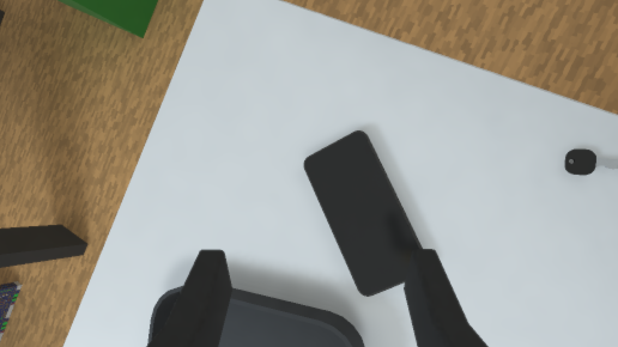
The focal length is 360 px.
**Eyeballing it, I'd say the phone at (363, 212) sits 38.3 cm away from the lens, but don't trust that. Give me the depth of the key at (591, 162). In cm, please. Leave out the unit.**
26.3

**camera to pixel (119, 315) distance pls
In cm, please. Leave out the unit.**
42.2

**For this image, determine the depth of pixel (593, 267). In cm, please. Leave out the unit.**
26

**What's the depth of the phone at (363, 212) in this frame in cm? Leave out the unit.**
31.9

